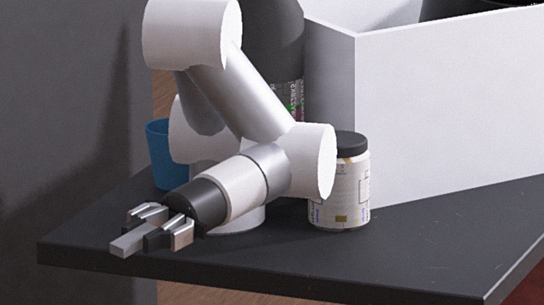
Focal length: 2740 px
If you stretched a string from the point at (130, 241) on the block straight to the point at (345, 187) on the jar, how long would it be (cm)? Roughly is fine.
36
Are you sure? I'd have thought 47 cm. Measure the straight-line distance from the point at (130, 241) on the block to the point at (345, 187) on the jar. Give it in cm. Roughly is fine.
36
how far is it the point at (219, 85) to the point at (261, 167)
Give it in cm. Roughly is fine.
11
